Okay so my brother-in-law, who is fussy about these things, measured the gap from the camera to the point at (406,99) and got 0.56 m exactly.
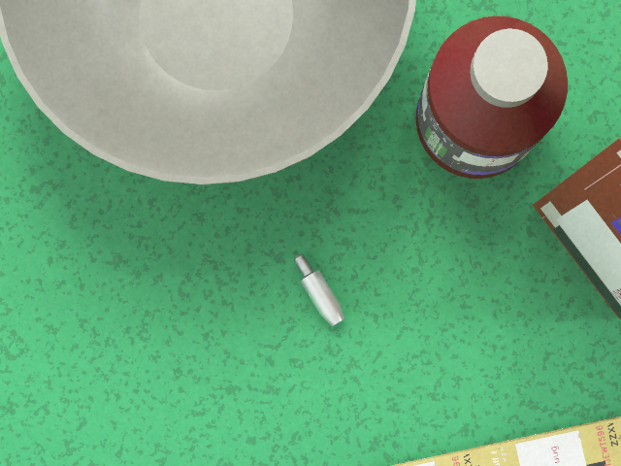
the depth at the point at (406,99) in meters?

0.56 m.

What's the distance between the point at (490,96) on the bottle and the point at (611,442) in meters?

0.15 m.

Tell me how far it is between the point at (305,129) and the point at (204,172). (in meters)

0.041 m.

